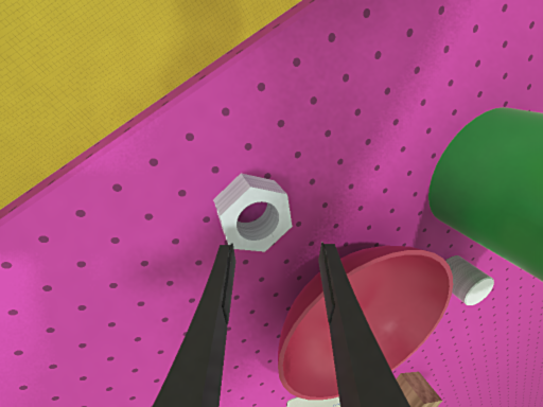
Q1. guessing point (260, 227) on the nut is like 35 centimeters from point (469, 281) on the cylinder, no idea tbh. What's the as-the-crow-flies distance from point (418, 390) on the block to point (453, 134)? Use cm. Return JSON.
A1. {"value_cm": 26.8}

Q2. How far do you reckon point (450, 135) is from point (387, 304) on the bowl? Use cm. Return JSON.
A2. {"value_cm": 13}

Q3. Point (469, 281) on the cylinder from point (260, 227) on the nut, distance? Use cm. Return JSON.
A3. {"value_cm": 17.6}

